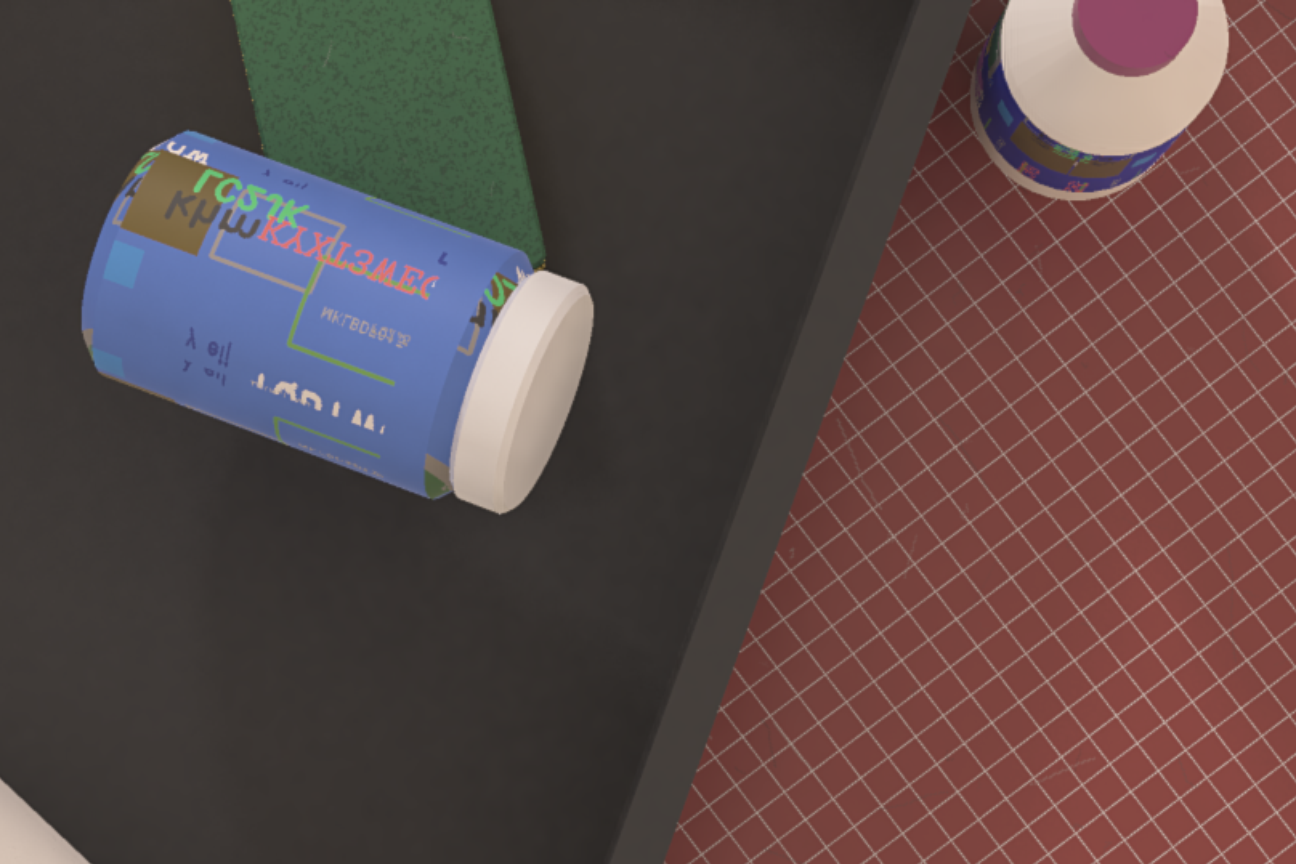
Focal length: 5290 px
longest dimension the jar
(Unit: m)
0.13 m
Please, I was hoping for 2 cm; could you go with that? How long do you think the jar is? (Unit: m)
0.13 m
